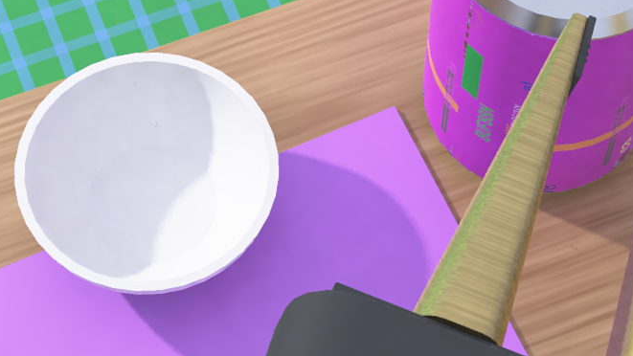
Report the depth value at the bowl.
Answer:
About 28.1 inches.
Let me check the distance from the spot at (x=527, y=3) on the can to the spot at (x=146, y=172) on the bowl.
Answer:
Just about 6 inches.
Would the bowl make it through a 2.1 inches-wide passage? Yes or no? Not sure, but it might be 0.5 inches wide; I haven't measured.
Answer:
no
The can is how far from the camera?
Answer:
The depth is 24.5 inches.
